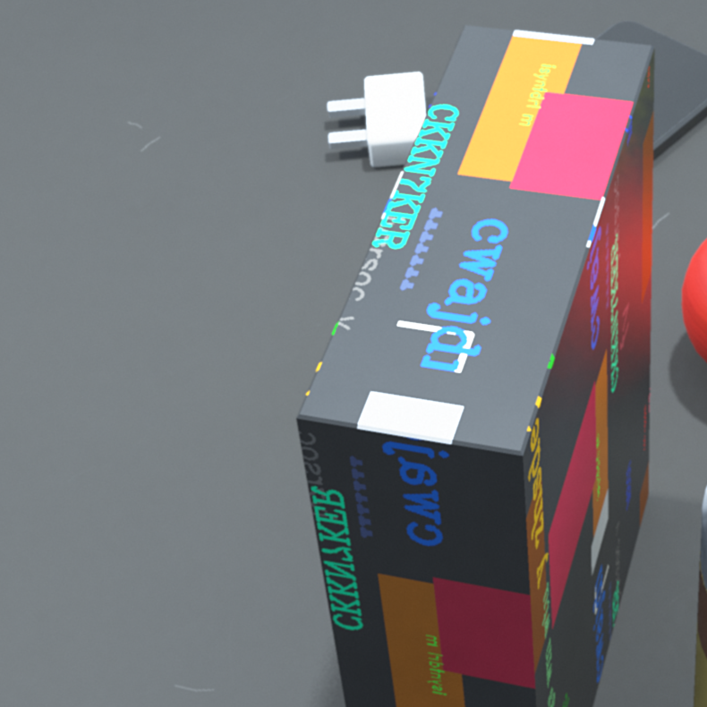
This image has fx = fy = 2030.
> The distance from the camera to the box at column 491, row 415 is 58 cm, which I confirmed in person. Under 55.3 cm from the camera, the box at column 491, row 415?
no
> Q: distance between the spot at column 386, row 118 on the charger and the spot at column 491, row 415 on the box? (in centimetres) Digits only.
46.3
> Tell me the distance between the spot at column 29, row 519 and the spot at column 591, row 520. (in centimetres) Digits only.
28.4
